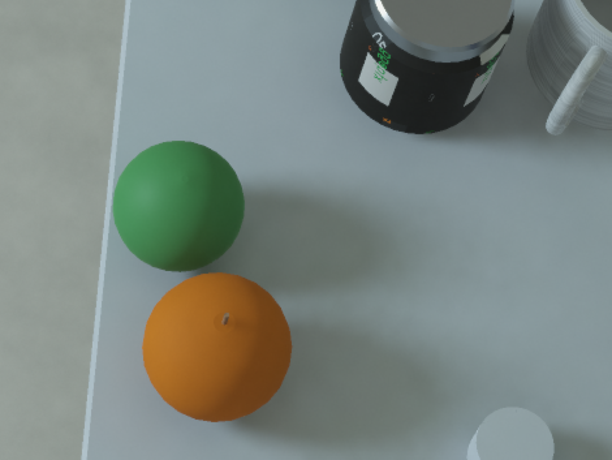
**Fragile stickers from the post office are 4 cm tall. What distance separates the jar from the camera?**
124 cm

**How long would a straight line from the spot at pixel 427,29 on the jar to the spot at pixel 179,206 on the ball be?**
15 cm

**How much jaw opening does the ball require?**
7 cm

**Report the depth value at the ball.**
121 cm

